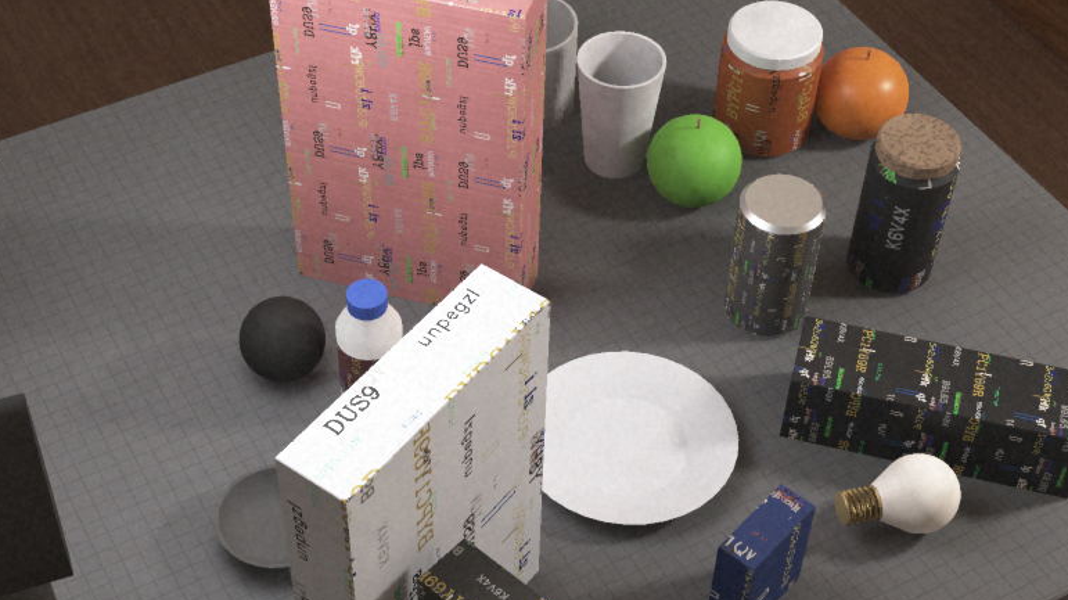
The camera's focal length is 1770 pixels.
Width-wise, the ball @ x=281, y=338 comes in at 0.064m.
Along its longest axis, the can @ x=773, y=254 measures 0.13m.
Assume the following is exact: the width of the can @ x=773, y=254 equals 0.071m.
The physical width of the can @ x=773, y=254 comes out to 0.071m.
